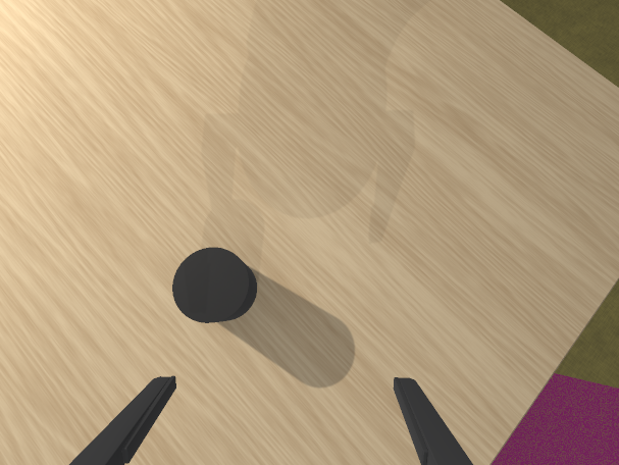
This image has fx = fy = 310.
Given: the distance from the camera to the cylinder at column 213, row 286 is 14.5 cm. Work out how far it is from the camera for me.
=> That's given as 14.5 cm.
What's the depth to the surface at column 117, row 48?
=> 21.6 cm.
